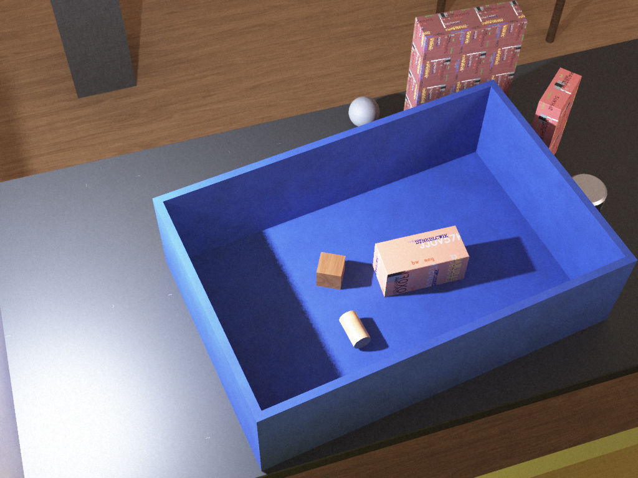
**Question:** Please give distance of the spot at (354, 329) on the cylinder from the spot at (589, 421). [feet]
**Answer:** 3.8 ft

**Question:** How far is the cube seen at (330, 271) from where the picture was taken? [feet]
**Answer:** 4.9 ft

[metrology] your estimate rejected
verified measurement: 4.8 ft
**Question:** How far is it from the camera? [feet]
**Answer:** 4.8 ft

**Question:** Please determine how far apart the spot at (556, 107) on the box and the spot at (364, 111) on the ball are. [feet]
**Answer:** 1.1 ft

